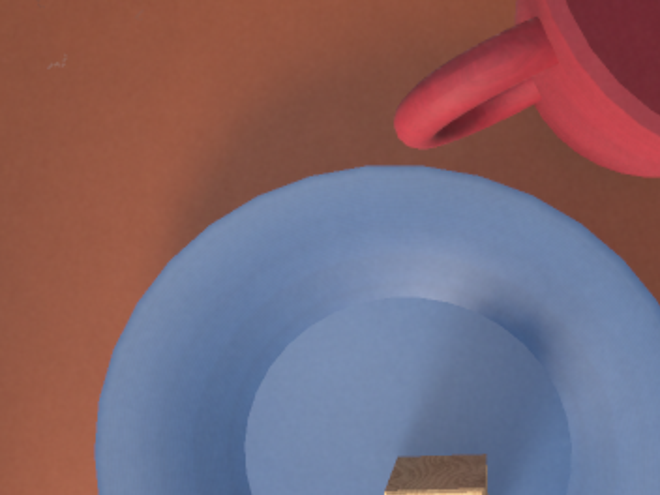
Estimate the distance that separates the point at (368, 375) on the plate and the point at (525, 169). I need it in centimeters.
8.4 cm

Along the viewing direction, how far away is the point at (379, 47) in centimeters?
23.5 cm

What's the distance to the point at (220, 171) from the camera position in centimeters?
25 cm

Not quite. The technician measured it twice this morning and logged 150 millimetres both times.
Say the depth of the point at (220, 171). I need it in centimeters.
15 cm

